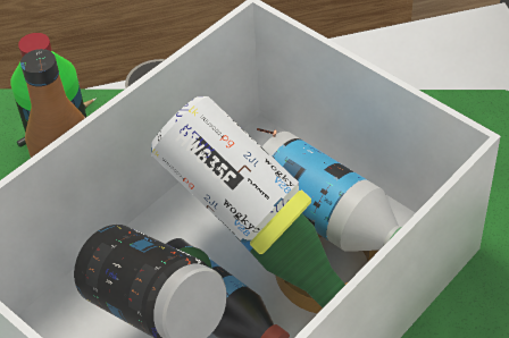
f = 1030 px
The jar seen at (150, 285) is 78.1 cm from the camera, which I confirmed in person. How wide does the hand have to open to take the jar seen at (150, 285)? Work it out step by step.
Distance from the camera ≈ 78.1 cm (from the question)
Edge pixels: (130, 323), (169, 246)
Size in pixels = sqrt((169 - 130)^2 + (323 - 246)^2) = 86 px
True size = distance from the camera * size in pixels / focal length = 78.1 * 86 / 1030 = 6.5 cm
